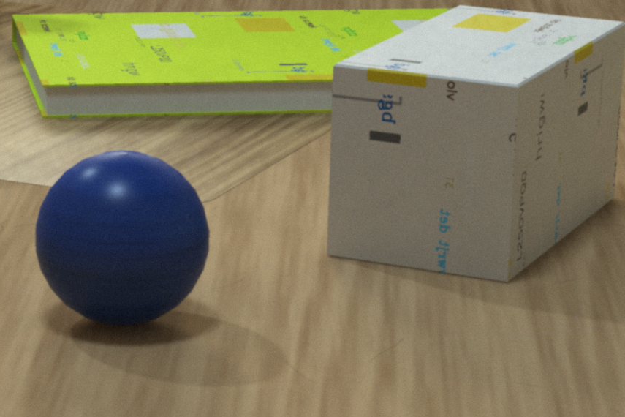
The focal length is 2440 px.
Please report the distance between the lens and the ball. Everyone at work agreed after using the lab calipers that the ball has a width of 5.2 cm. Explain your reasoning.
Real span = 5.2 cm (from the question)
Endpoints: (36, 238), (208, 238)
Span in pixels = 208 - 36 = 172 px
Depth = focal length · real span / span in pixels = 2440 · 5.2 / 172 = 73.8 cm
